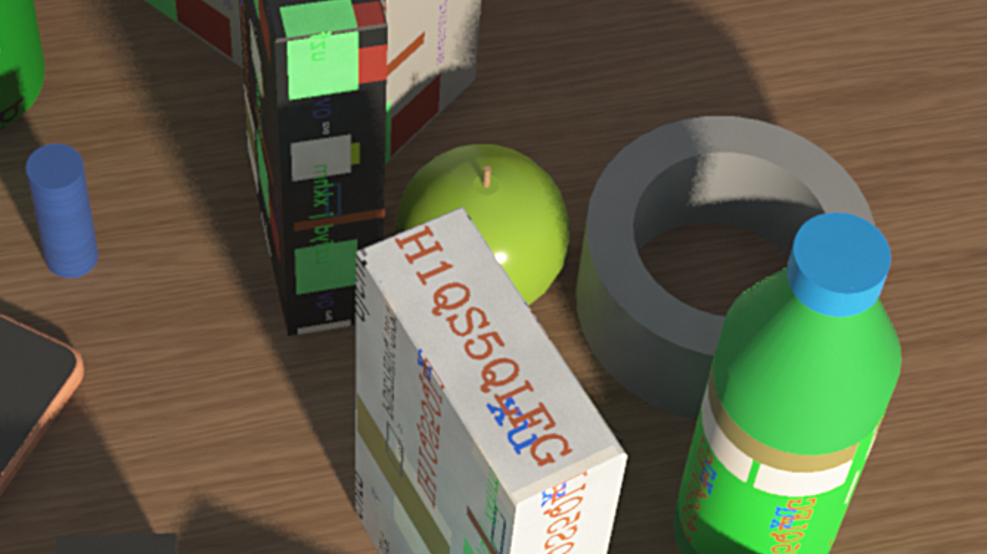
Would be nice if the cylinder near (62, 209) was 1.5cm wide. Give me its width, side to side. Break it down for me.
Distance from the camera ~ 85.4 cm
Edge pixels: (35, 215), (89, 206)
Apparent span = sqrt((89 - 35)**2 + (215 - 206)**2) = 55 px
Focal length ~ 2280 px
Real span = distance from the camera * apparent span / focal length = 85.4 * 55 / 2280 = 2.1 cm
